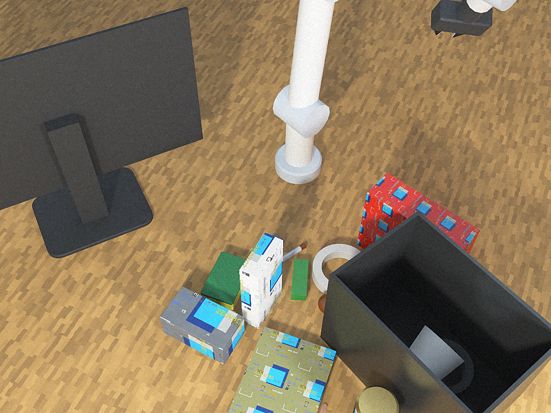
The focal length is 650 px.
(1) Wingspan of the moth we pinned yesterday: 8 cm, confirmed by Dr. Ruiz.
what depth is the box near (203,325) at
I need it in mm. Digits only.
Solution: 1128
